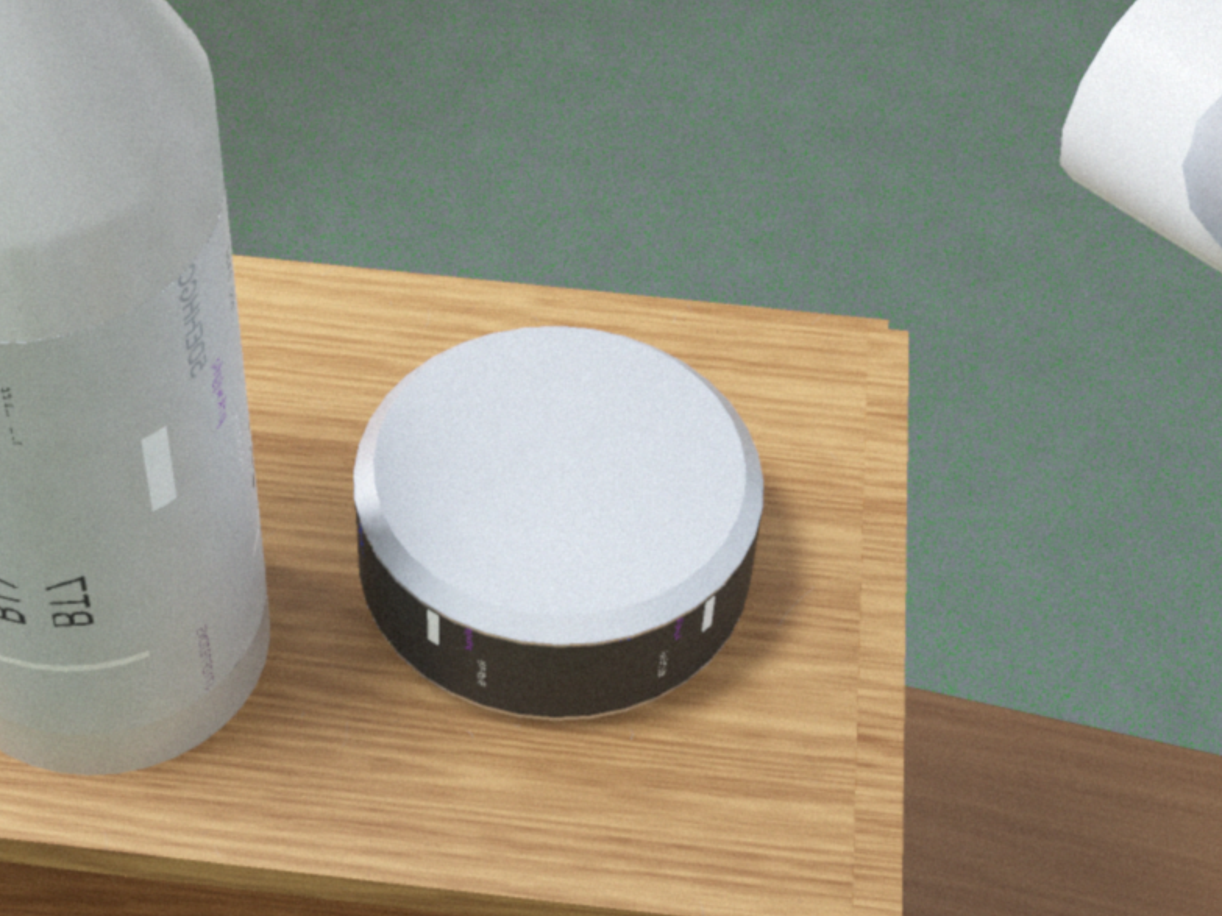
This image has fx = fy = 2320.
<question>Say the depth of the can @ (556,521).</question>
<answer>Approximately 46.9 cm</answer>
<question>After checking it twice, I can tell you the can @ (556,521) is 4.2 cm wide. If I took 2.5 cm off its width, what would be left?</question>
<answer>1.7 cm</answer>
